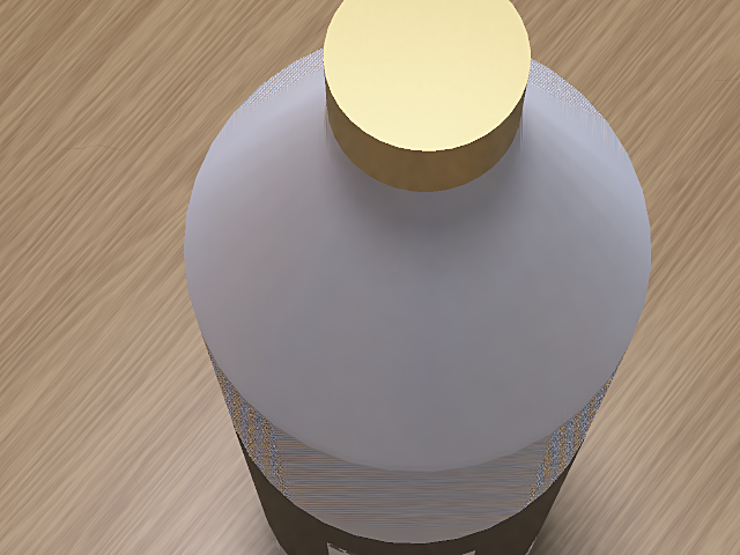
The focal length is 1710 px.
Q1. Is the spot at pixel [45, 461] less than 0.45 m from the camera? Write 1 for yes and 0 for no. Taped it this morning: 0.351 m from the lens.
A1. 1

